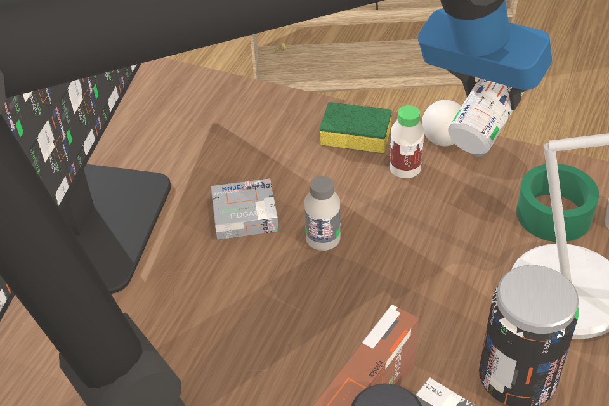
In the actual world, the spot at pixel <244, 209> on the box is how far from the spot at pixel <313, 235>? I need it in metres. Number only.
0.103

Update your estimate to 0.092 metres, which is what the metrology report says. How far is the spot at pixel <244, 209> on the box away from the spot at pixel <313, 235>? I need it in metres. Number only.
0.092

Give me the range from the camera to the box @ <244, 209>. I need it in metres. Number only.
1.066

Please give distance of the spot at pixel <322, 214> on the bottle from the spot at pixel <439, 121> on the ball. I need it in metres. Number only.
0.228

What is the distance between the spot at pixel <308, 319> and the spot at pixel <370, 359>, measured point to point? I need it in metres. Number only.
0.151

